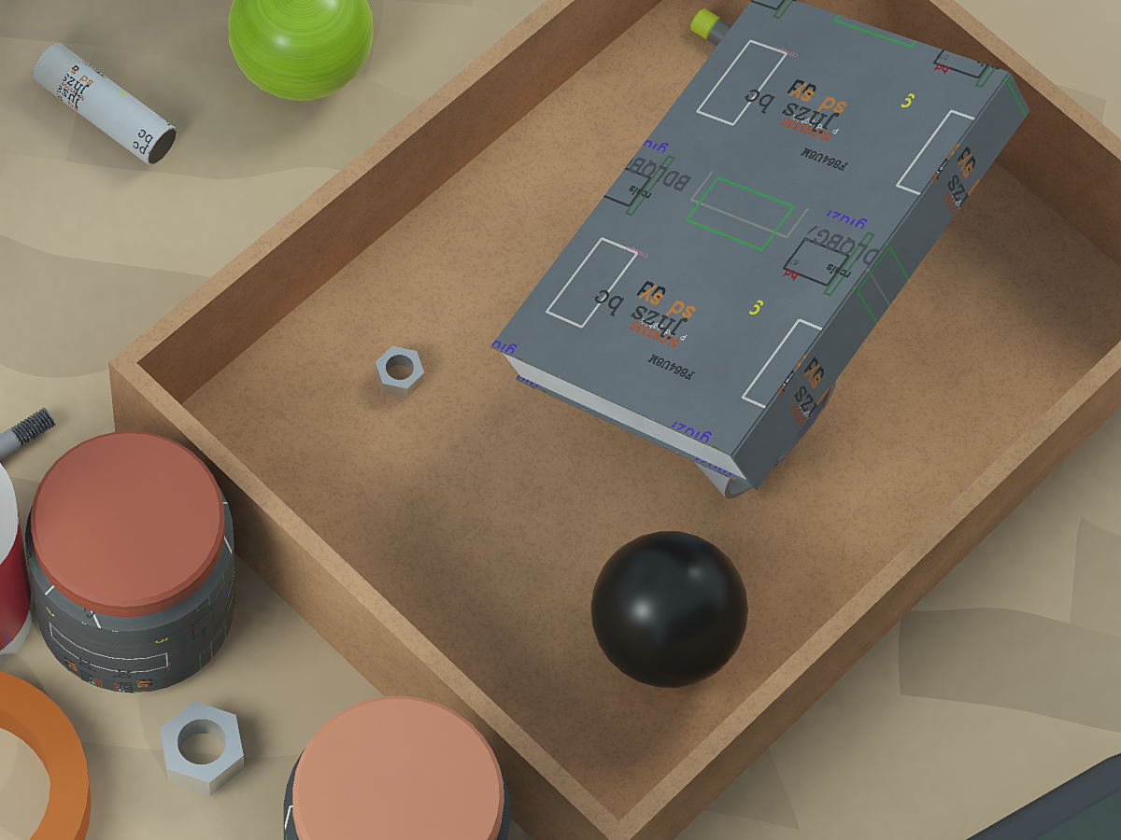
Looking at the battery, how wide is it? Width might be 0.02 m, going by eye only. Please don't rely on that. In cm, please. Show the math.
Depth ≈ 156.6 cm
Endpoints: (91, 121), (117, 86)
Size in pixels = √((117 - 91)² + (121 - 86)²) = 44 px
Focal length ≈ 3440 px
Physical size = depth · size in pixels / focal length = 156.6 · 44 / 3440 = 2.0 cm
